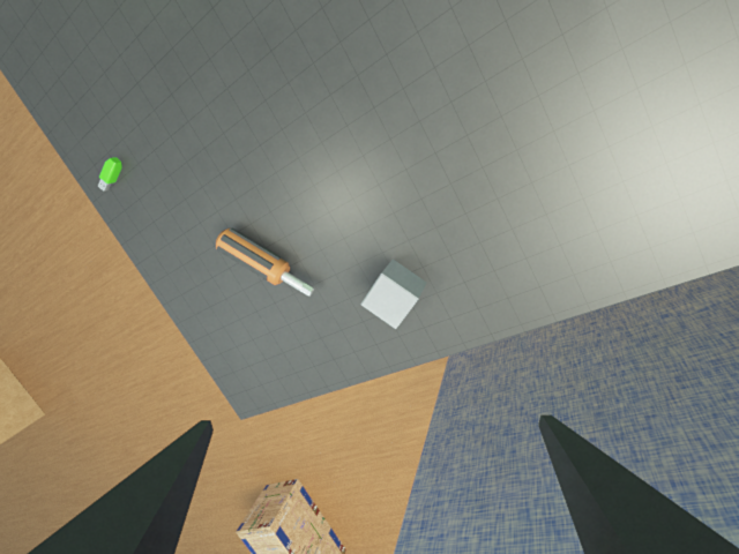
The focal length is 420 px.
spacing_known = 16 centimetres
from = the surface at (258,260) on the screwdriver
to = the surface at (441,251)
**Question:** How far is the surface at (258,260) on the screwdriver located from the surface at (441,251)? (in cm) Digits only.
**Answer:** 16

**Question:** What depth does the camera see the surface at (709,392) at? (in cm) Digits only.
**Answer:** 62.4

